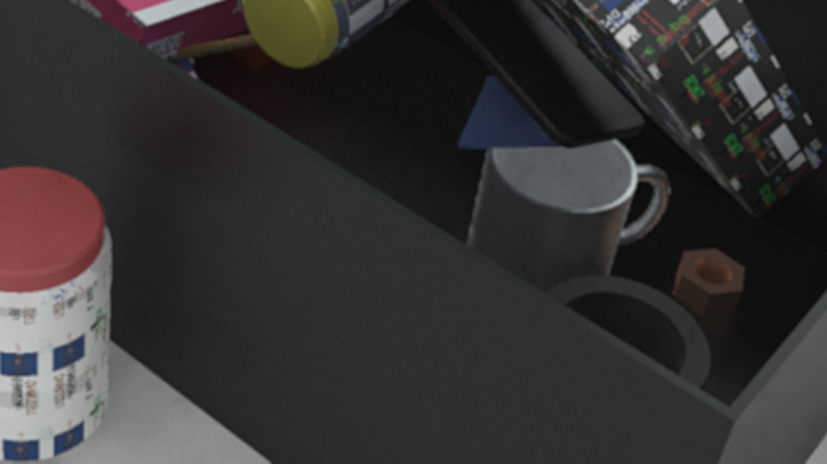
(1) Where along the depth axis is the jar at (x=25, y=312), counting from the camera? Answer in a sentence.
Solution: Its depth is about 724 mm.
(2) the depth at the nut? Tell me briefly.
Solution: Close to 929 mm.
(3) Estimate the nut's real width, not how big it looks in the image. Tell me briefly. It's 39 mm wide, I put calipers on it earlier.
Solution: Using the given value, 39 mm.
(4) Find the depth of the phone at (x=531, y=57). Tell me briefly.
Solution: 885 mm.
